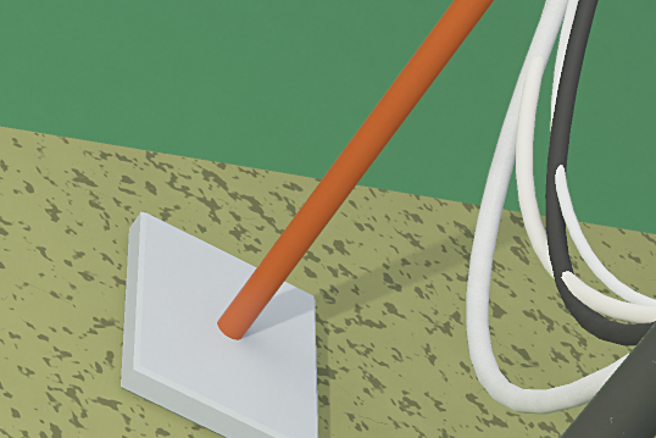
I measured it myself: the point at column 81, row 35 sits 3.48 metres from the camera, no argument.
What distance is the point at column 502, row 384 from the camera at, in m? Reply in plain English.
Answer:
The depth is 1.39 metres.
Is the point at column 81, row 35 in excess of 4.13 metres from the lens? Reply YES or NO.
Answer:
NO
